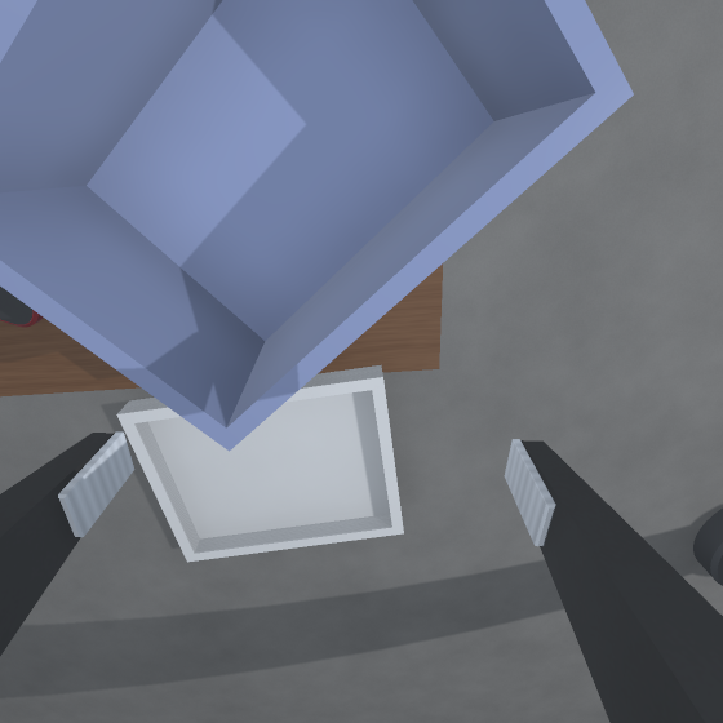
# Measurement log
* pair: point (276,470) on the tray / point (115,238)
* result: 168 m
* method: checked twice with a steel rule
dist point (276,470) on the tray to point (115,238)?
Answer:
168 m can't be right. It looks like about 168 millimetres.
